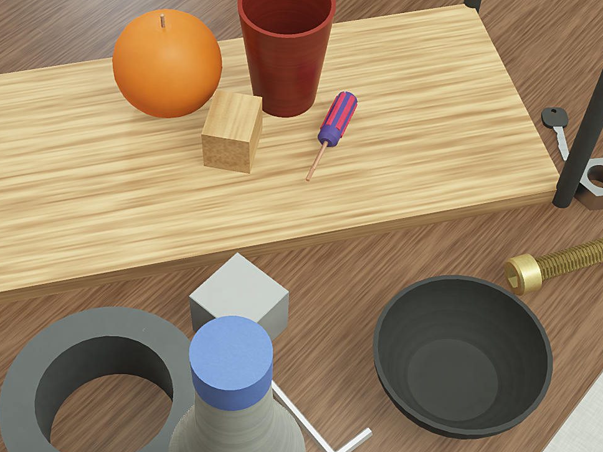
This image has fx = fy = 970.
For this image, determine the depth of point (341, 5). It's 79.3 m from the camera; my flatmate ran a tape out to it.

That 79.3 m doesn't fit this picture. I'd estimate 79.3 centimeters.

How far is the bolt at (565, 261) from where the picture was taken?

63.3 centimeters

